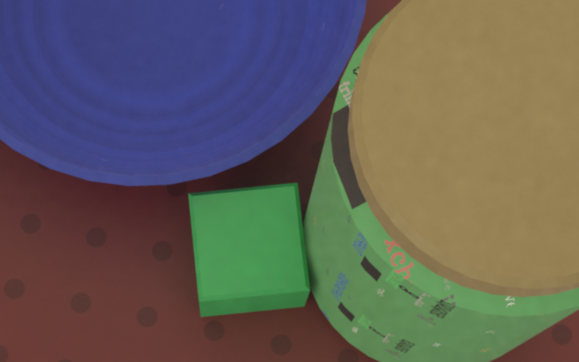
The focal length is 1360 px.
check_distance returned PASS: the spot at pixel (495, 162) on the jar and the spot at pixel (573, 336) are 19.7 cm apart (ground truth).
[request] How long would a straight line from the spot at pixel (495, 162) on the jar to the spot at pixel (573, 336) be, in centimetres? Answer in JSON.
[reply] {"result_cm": 19.7}
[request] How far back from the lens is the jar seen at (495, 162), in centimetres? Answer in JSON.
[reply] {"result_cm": 36.7}
